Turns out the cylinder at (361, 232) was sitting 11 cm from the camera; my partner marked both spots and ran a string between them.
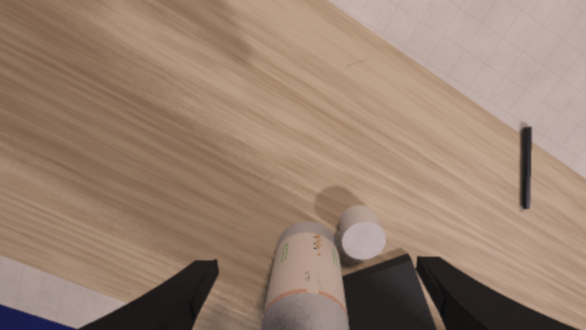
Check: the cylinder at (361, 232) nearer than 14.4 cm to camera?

yes

